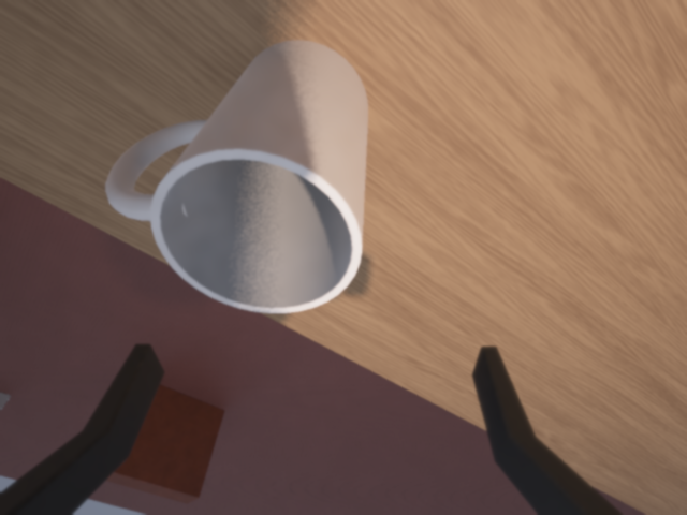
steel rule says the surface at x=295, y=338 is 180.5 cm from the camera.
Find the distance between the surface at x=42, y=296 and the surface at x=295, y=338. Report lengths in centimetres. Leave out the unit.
109.2
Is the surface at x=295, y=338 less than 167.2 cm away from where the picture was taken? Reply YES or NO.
NO
